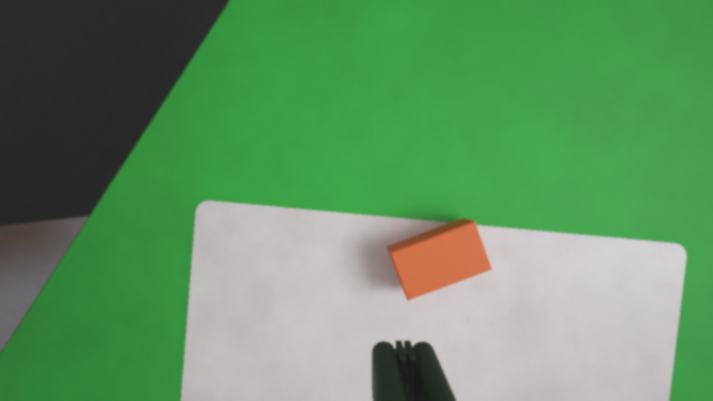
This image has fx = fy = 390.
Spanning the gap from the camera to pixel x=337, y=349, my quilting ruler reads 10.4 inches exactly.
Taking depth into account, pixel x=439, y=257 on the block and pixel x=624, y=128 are 6.2 inches apart.
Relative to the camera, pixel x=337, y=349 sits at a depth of 10.4 inches.
